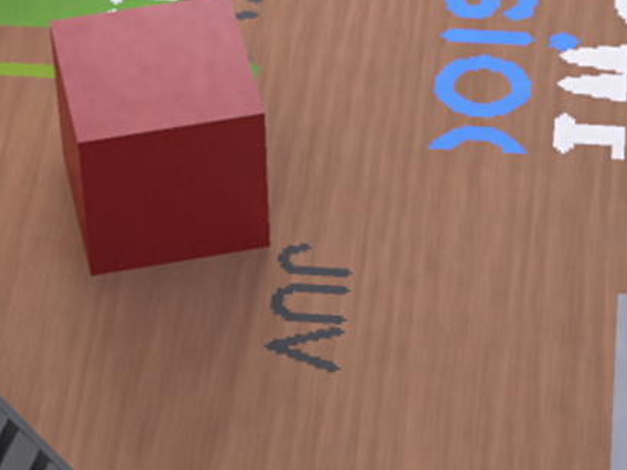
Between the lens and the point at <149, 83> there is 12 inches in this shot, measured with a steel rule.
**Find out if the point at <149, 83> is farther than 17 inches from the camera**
No.

